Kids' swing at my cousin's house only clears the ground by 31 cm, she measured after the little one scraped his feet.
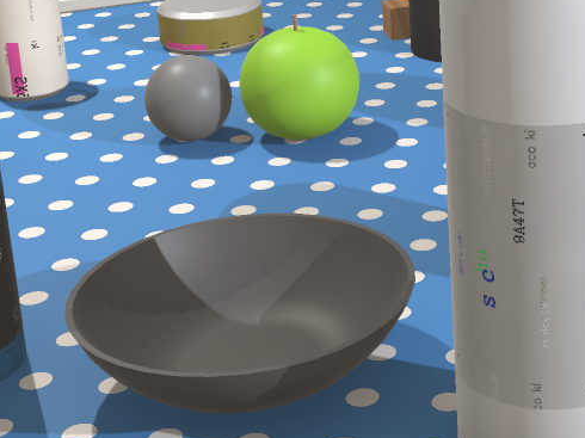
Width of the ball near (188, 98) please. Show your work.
Depth ≈ 85.4 cm
Edge pixels: (145, 97), (232, 97)
Span in pixels = 232 − 145 = 87 px
Focal length ≈ 1320 px
True span = depth × span in pixels / focal length = 85.4 × 87 / 1320 = 5.6 cm
